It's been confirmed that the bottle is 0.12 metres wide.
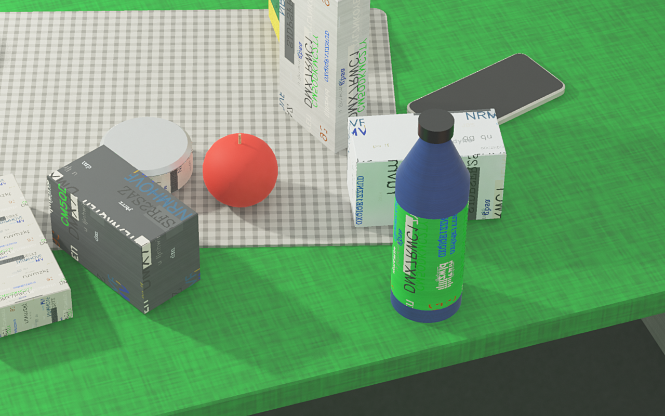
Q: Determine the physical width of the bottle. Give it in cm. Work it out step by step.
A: Physical size ≈ 12.0 cm (given)
Answer: 12.0 cm
